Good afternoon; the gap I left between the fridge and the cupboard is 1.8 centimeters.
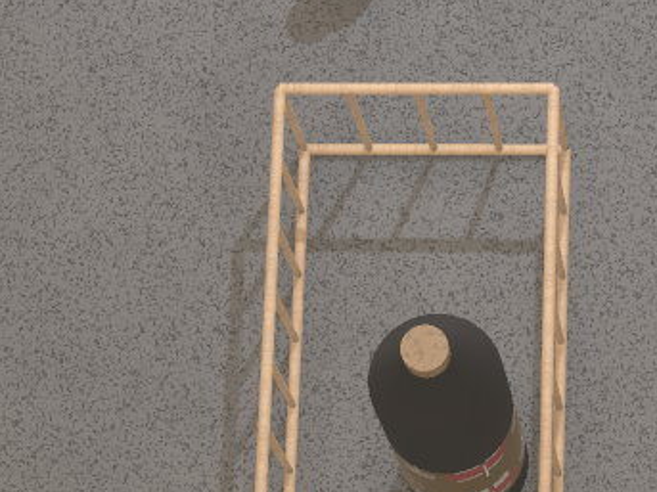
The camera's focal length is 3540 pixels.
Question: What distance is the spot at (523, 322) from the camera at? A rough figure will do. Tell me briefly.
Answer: Somewhere near 252 centimeters.

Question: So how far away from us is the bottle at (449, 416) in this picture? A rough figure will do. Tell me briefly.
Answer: It's about 224 centimeters away.

